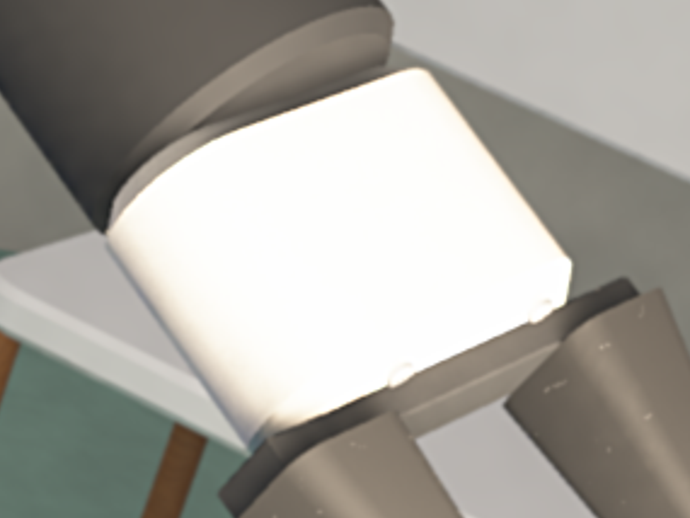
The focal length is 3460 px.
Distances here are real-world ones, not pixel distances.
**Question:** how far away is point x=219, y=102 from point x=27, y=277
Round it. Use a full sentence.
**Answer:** Going straight from point x=27, y=277 to point x=219, y=102 covers 162 cm.

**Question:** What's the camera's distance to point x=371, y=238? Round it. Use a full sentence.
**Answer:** The depth of point x=371, y=238 is 53 cm.

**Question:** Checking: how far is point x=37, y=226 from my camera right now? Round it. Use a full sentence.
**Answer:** Measured from the camera, point x=37, y=226 is 360 cm away.

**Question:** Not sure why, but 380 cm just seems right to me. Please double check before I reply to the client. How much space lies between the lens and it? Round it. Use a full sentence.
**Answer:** The range from the camera to point x=37, y=226 is 360 cm.

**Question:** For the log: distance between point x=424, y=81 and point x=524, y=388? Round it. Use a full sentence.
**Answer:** A straight line from point x=424, y=81 to point x=524, y=388 would be 5 cm long.

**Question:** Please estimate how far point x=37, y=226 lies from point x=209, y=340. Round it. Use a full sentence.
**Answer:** Between point x=37, y=226 and point x=209, y=340, the distance is 309 cm.

